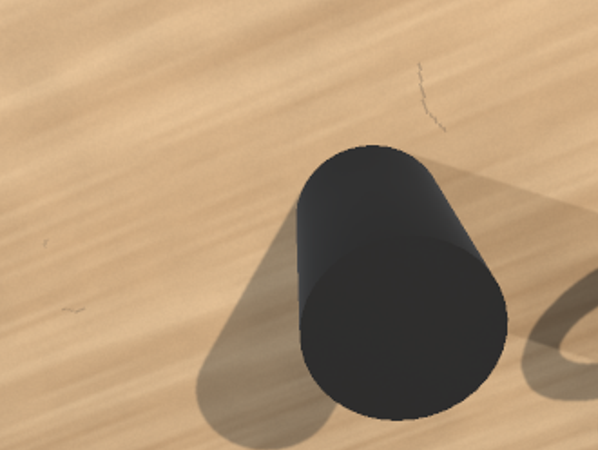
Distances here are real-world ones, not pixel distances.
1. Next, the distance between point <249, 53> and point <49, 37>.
4.9 cm.
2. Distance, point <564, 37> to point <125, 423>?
16.4 cm.
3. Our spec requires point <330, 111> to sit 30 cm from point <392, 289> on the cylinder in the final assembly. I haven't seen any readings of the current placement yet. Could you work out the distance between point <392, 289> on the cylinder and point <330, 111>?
6.9 cm.
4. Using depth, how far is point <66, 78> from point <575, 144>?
13.3 cm.
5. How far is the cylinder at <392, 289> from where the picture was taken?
14.4 cm.
